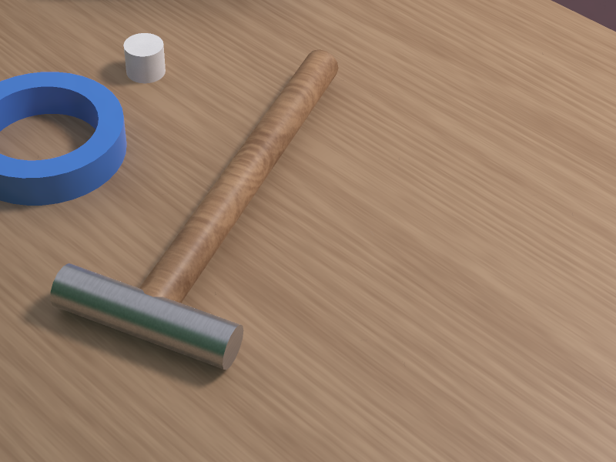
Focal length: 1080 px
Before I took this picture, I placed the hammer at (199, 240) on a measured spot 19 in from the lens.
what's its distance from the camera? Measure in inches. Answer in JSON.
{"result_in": 19}
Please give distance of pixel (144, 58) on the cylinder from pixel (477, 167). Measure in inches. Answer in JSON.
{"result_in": 7.3}
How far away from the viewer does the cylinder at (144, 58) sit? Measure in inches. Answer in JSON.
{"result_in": 22.7}
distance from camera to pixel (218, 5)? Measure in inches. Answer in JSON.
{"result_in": 25.4}
